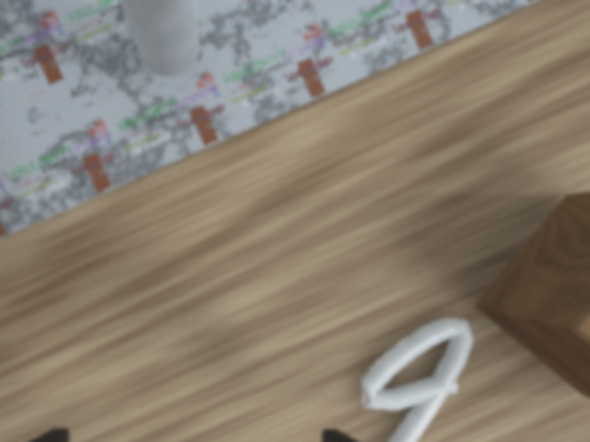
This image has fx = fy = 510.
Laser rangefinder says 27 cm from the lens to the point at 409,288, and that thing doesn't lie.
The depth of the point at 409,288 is 27 cm.
